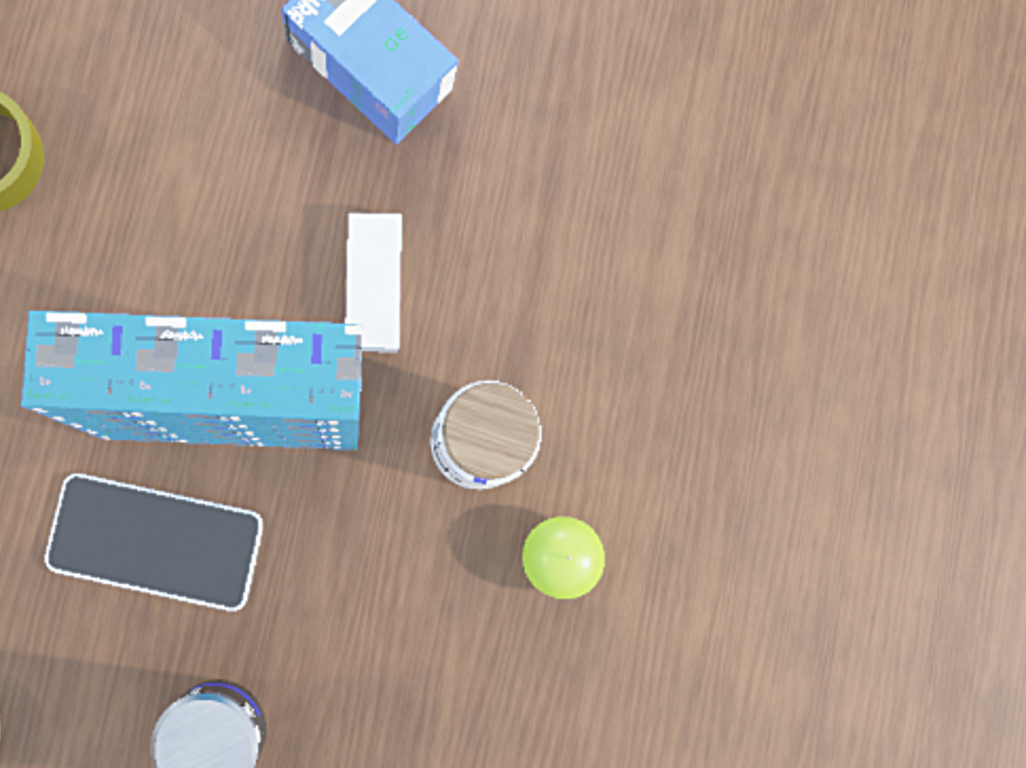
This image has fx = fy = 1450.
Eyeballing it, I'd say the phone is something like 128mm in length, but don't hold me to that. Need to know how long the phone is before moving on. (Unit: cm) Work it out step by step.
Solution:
Distance ≈ 111.7 cm
Edges: (56, 520), (252, 563)
Apparent size = √((252 − 56)² + (563 − 520)²) = 201 px
Physical size = distance × apparent size / focal length = 111.7 × 201 / 1450 = 15.5 cm
